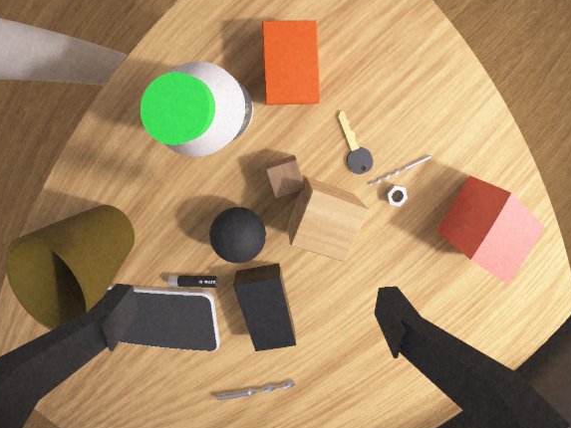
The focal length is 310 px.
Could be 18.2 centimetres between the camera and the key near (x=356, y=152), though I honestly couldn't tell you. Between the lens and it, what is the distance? Roughly 23.2 centimetres
